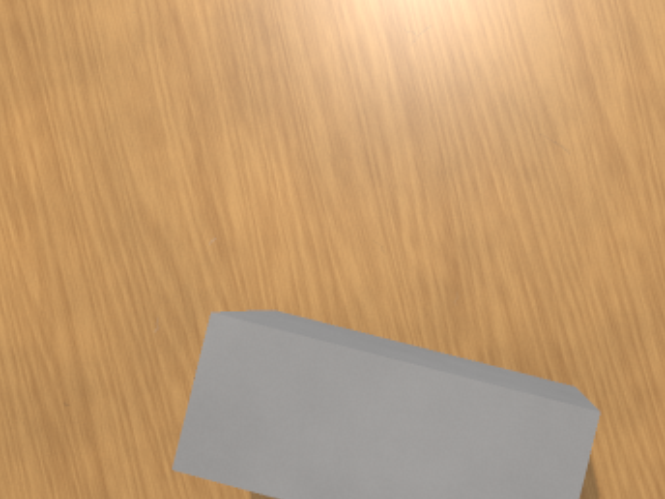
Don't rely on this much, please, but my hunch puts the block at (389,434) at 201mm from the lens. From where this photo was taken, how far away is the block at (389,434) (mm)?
222
